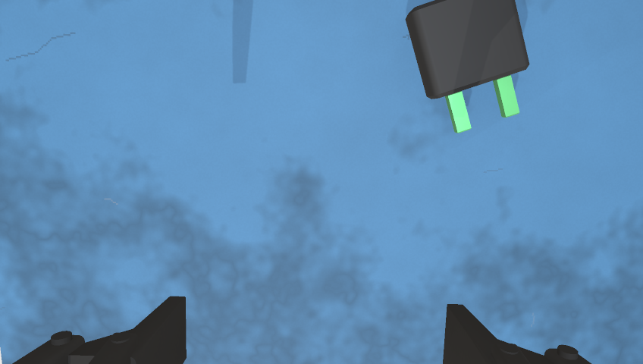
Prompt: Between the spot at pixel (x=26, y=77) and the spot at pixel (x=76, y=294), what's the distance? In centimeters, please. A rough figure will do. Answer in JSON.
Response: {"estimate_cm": 10}

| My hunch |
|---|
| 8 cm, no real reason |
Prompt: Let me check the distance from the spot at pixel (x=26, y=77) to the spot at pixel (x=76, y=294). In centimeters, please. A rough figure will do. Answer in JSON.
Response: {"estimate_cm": 10}

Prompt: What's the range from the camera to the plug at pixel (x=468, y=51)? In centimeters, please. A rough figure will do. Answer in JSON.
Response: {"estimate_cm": 17}

